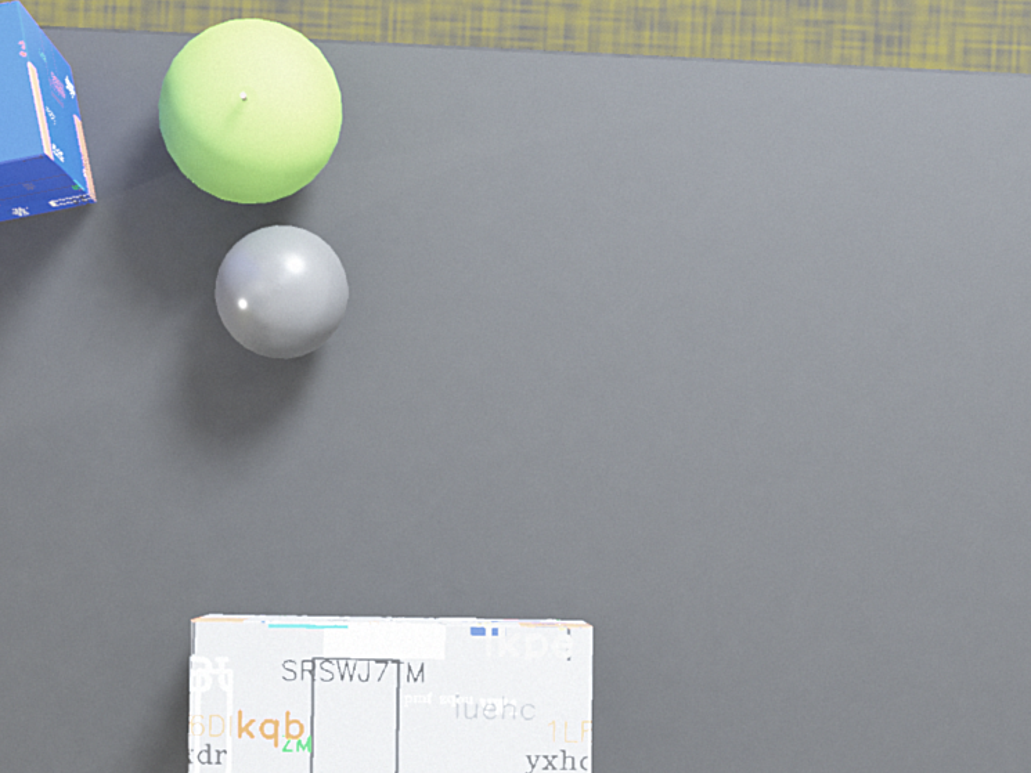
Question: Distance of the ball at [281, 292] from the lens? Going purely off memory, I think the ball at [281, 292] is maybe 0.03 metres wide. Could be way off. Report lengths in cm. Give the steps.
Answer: Actual size ≈ 5.6 cm
Opposite edges: (216, 291), (346, 291)
Apparent size = 346 - 216 = 130 px
Focal length ≈ 2970 px
Depth = focal length × actual size / apparent size = 2970 × 5.6 / 130 = 127.9 cm
